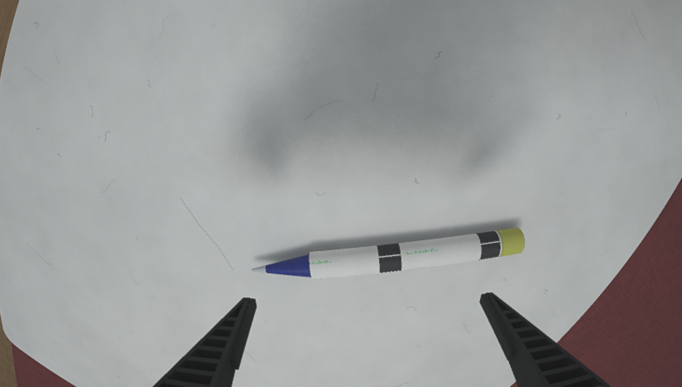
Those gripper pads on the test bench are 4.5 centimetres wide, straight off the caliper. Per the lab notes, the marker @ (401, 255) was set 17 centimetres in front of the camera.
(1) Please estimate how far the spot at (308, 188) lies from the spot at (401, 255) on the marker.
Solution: 5.5 centimetres
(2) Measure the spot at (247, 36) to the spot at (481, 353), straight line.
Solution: 24 centimetres
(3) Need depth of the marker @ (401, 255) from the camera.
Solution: 17 centimetres
